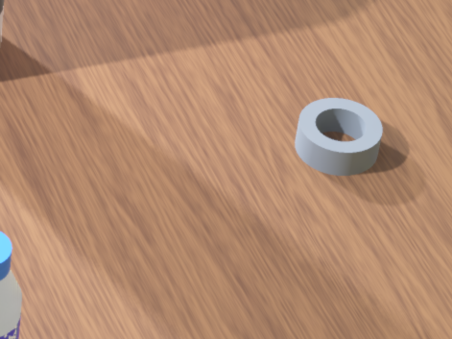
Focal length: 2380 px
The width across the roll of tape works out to 0.05 metres.
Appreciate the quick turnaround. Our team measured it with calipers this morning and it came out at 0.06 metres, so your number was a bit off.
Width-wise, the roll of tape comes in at 0.06 metres.
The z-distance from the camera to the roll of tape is 1.7 metres.
